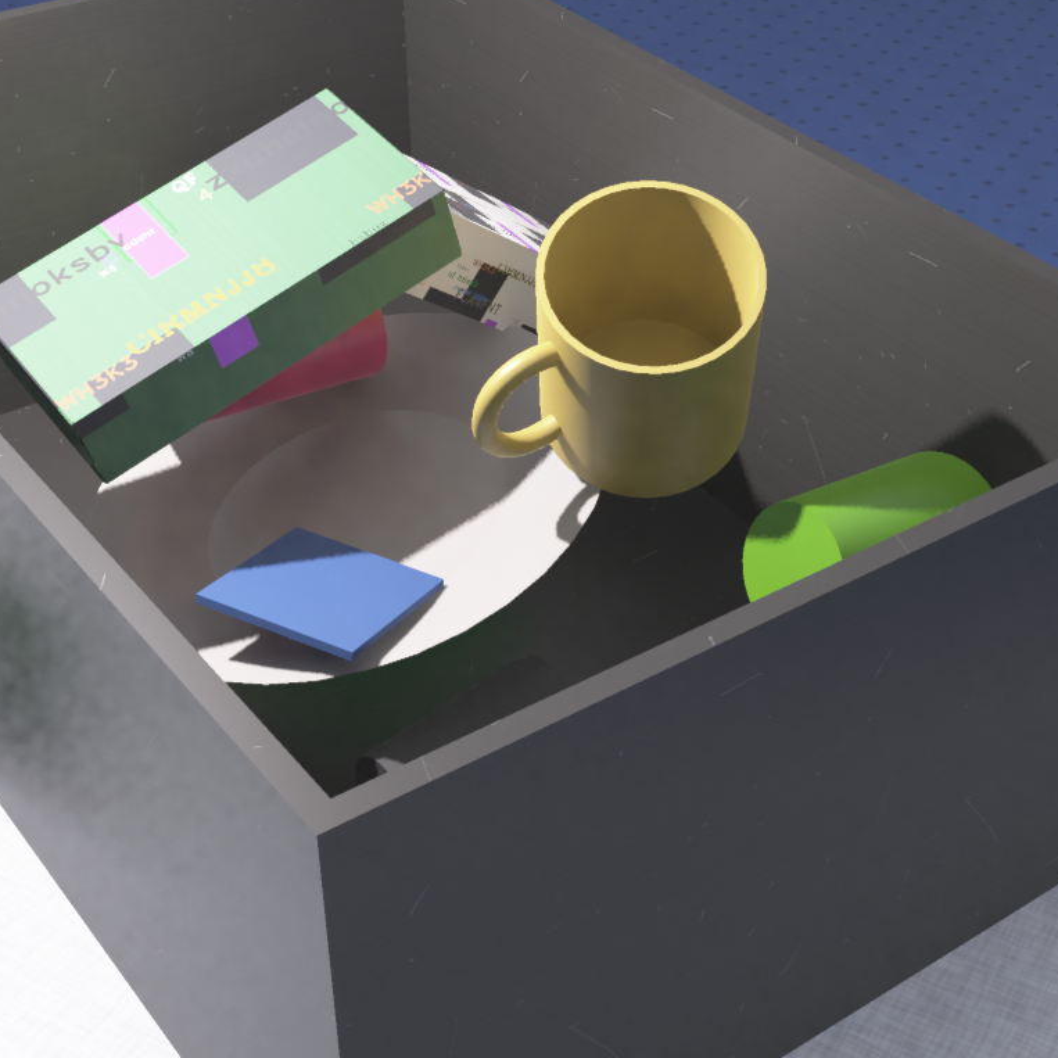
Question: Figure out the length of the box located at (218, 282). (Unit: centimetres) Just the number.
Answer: 17.6

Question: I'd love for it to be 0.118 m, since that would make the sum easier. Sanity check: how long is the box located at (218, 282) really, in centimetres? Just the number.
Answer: 17.6

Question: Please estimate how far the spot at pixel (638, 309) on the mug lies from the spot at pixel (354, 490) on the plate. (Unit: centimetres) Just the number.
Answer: 15

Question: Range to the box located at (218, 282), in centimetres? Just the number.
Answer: 78.4

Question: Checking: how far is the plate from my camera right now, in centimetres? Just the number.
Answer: 87.8

